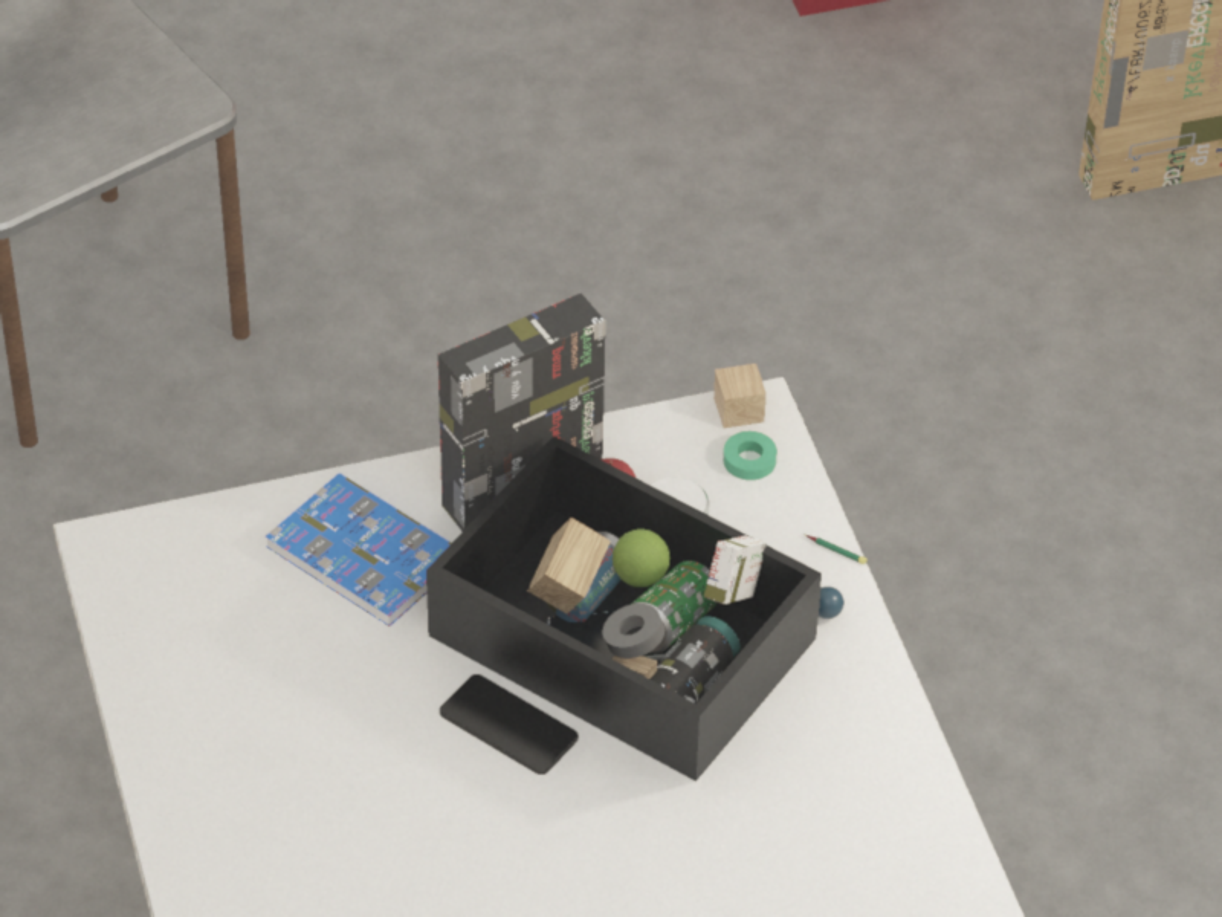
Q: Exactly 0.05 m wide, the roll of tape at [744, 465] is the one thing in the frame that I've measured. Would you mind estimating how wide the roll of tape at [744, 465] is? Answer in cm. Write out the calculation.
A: Real span ≈ 5.0 cm (your figure)
So the width is 5.0 cm.
